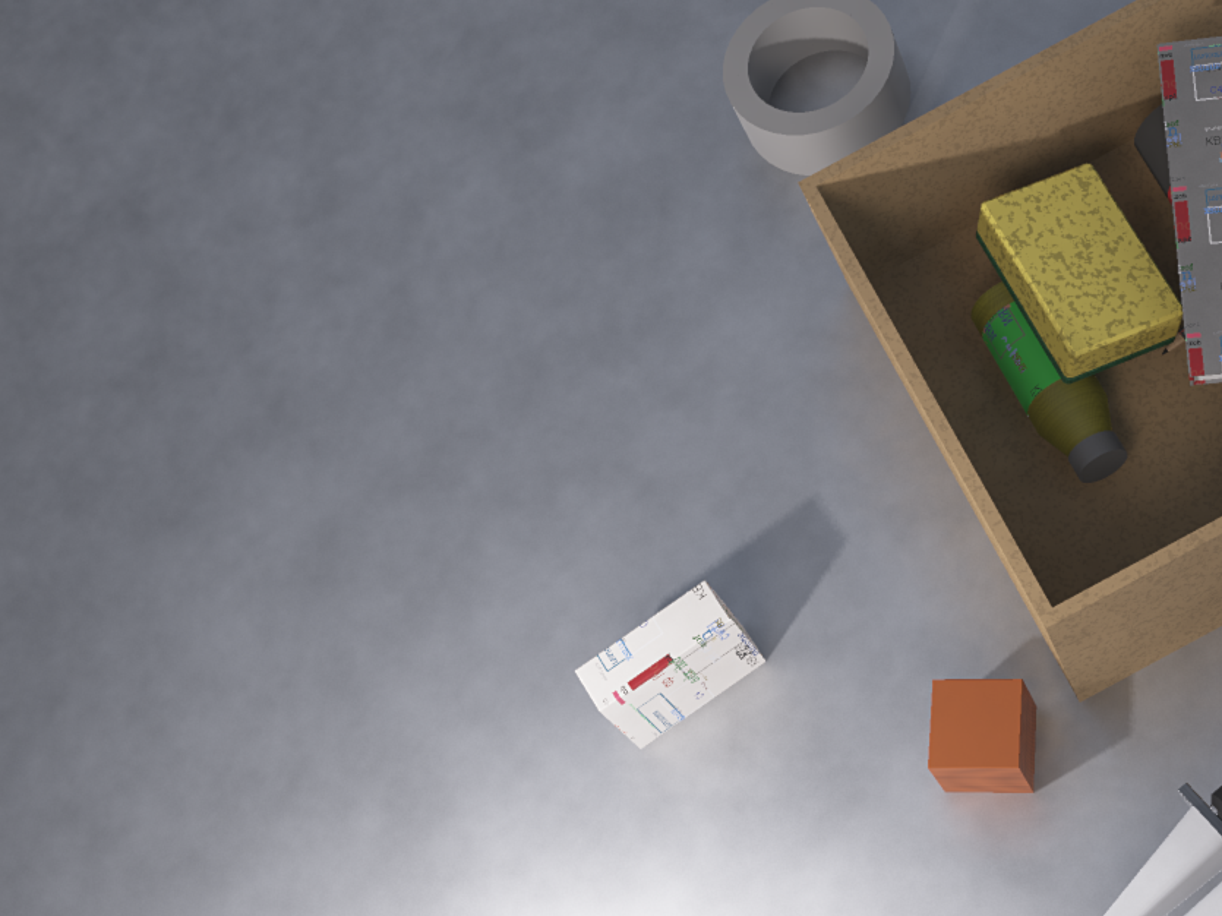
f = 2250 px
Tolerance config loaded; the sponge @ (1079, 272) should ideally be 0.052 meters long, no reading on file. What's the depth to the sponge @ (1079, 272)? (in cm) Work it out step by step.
Real size ≈ 11.4 cm
Edges: (1027, 186), (1131, 357)
Size in the image = √((1131 − 1027)² + (357 − 186)²) = 200 px
Depth = focal length × real size / size in the image = 2250 × 11.4 / 200 = 128.2 cm
